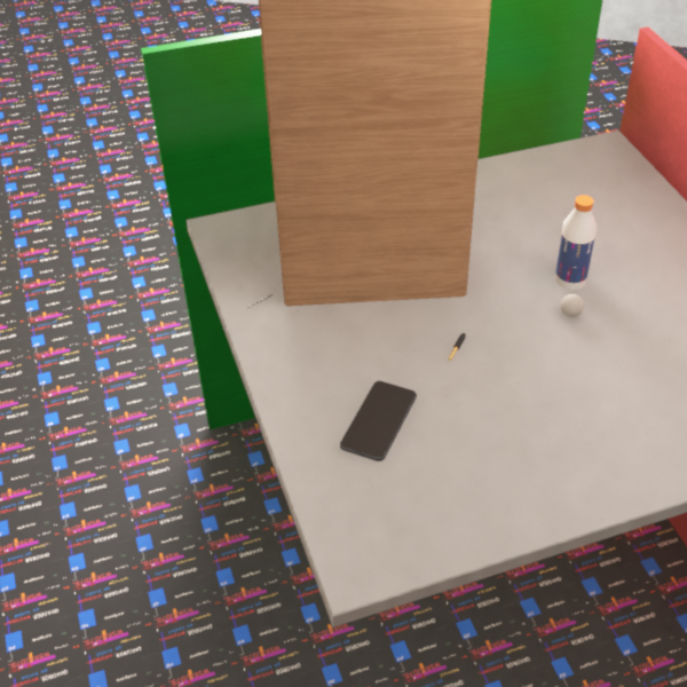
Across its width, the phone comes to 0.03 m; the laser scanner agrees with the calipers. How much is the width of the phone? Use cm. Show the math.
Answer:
True span ~ 3.0 cm (as stated)
There's nothing to calculate: the width is 3.0 cm.
